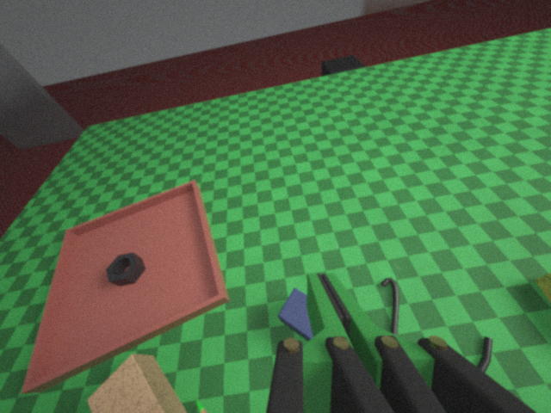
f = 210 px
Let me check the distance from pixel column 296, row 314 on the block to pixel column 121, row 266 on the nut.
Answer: around 26 cm
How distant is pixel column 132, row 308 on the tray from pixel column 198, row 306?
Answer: around 10 cm
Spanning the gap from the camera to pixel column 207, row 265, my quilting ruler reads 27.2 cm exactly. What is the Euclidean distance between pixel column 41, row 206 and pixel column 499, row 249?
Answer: around 70.7 cm
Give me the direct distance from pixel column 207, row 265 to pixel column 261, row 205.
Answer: around 11.3 cm
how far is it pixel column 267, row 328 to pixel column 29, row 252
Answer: around 39.7 cm
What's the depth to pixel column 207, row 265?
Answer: 27.2 cm
